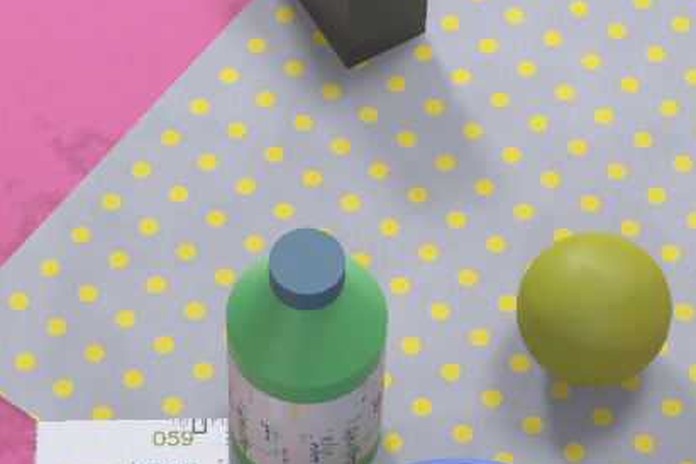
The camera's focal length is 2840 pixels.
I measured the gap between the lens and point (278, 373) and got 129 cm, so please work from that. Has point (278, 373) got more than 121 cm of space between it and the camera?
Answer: Yep
